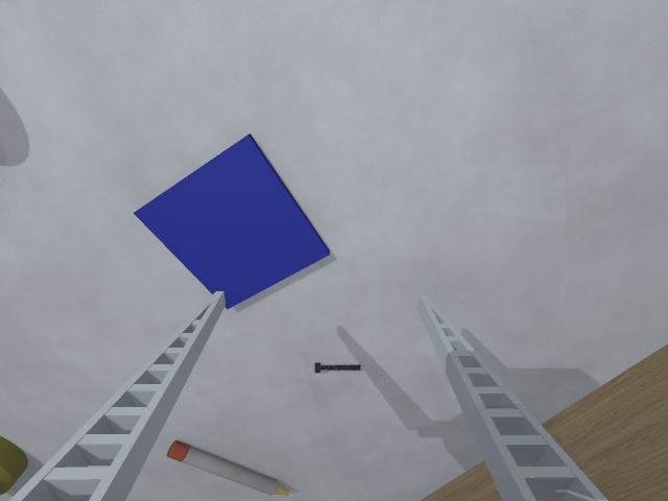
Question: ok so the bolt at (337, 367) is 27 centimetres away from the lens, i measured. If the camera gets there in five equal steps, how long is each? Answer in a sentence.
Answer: That would be 5.4 centimetres.

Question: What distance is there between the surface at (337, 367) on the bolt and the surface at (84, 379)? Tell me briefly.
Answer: 23.5 centimetres

